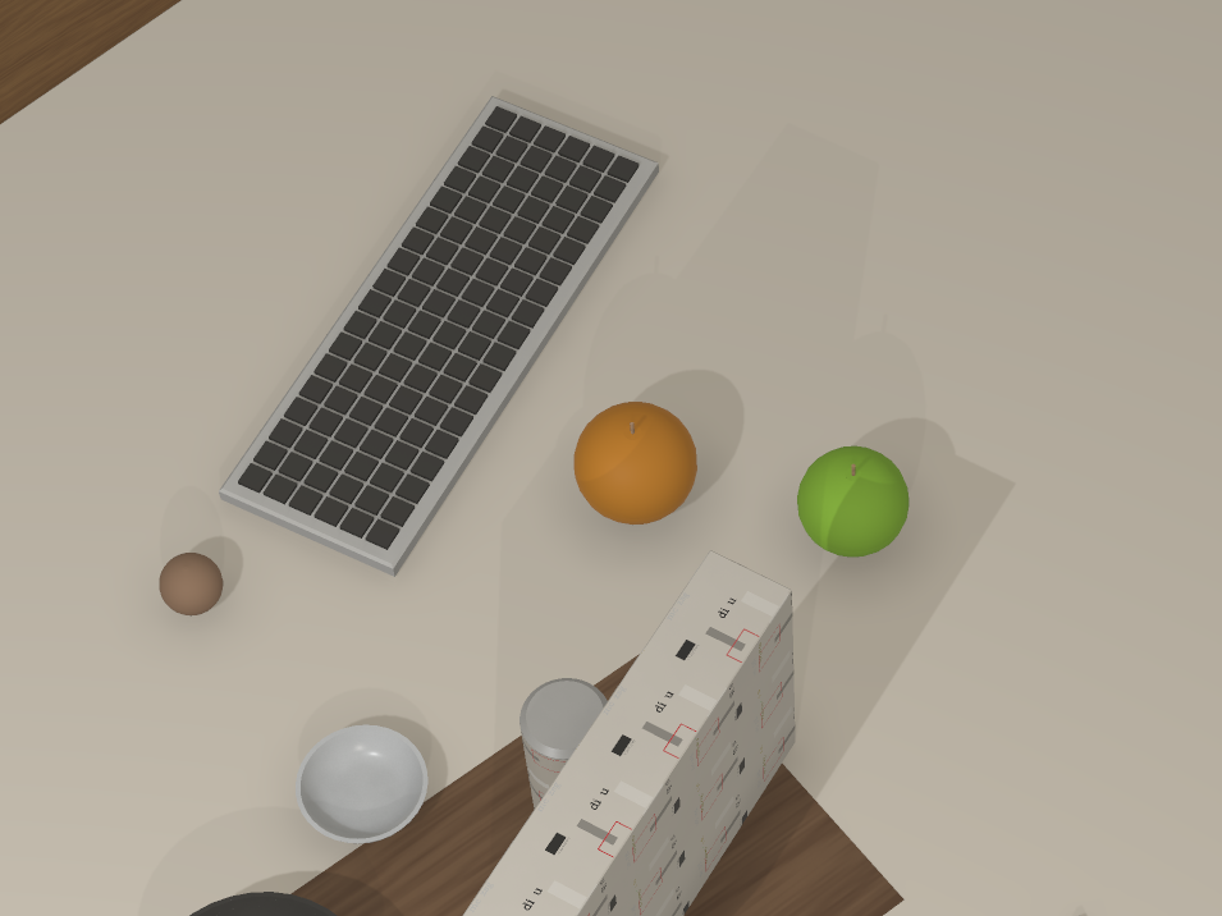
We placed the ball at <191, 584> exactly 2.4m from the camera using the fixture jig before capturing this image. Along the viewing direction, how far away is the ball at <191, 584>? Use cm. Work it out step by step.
Distance: about 240.0 cm, as given
No estimate is needed, so the answer is 240.0 cm.
